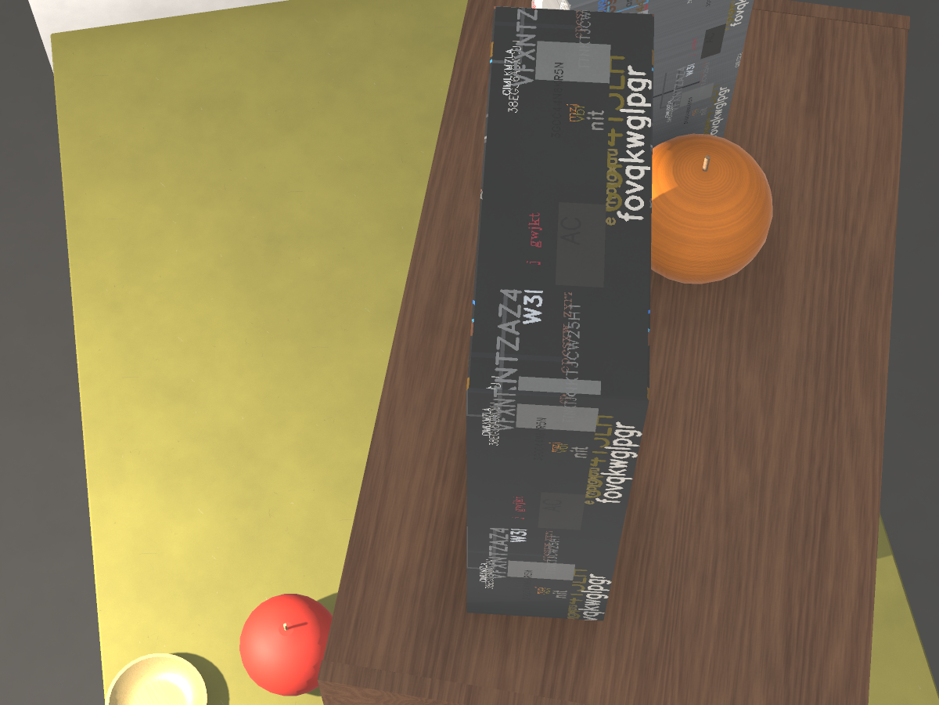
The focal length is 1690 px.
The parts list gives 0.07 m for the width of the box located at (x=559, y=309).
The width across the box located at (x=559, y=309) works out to 0.07 m.
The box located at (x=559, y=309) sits 0.67 m from the camera.
